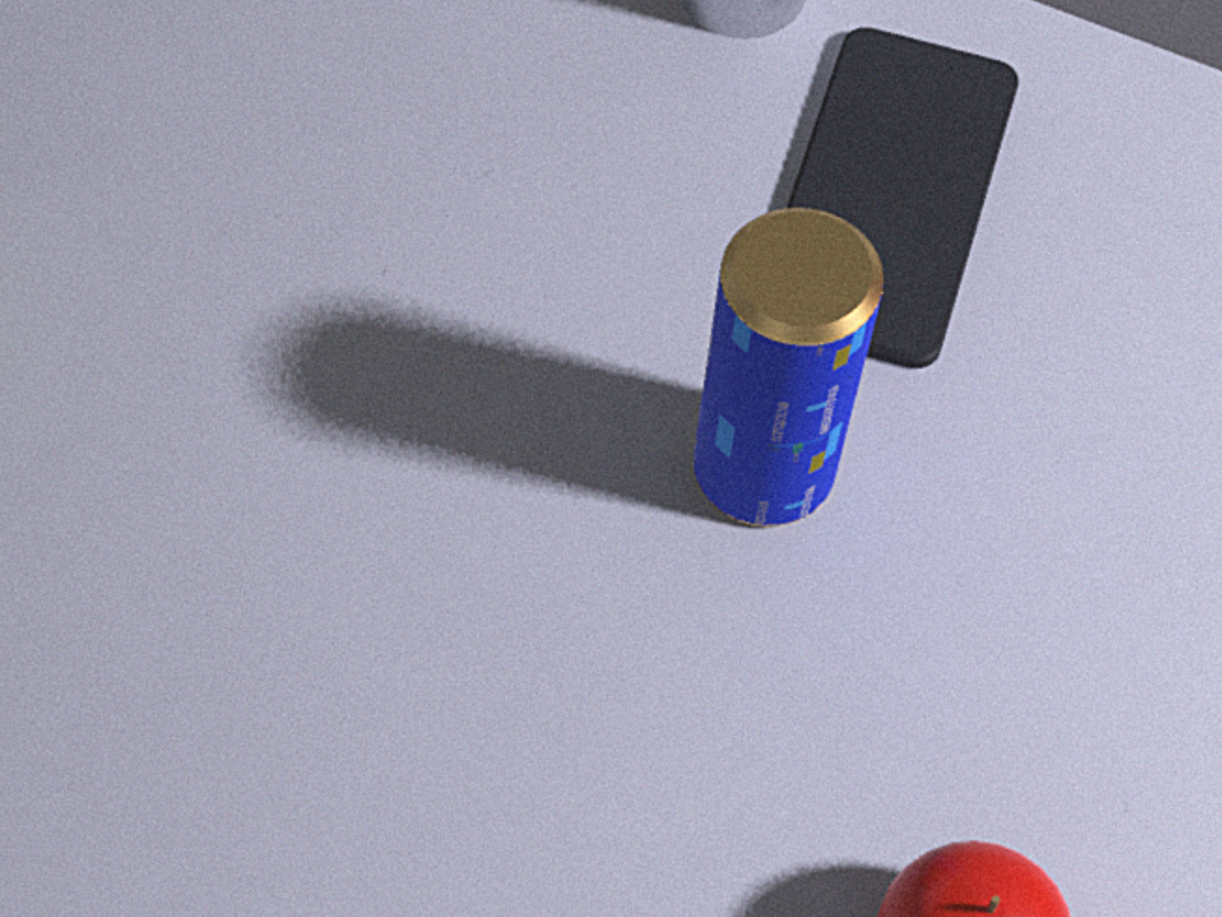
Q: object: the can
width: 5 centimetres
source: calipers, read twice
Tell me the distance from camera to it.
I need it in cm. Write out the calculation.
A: True size ≈ 5.0 cm (as stated)
Endpoints: (711, 348), (858, 385)
Size in the image = √((858 − 711)² + (385 − 348)²) = 152 px
Focal length ≈ 2440 px
Distance = focal length × true size ÷ size in the image = 2440 × 5.0 ÷ 152 = 80.3 cm
